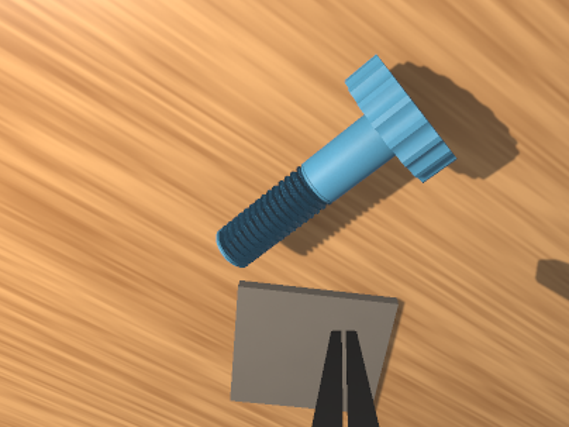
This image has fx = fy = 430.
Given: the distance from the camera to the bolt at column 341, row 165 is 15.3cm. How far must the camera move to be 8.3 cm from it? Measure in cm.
7 cm

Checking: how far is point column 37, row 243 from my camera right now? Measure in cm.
22.3 cm

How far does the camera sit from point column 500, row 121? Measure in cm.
17.2 cm

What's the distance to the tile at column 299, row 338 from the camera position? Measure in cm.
23.3 cm

